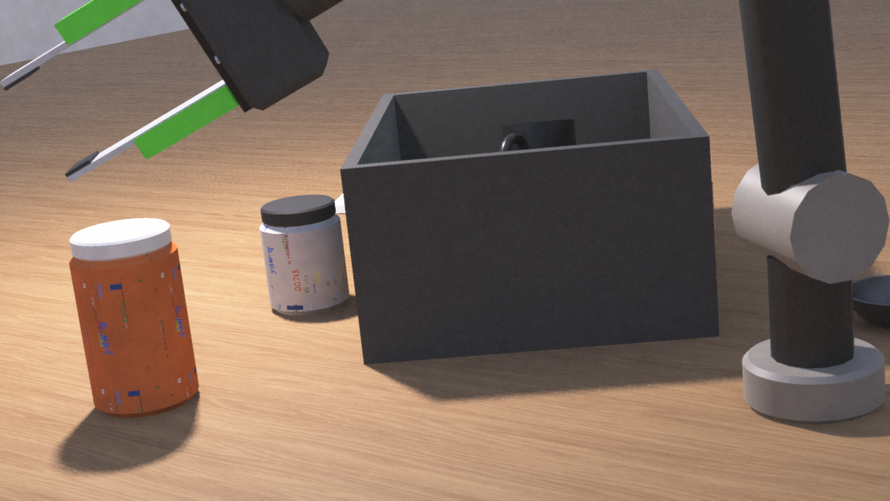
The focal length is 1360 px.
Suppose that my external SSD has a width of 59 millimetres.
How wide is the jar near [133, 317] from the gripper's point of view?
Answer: About 84 millimetres
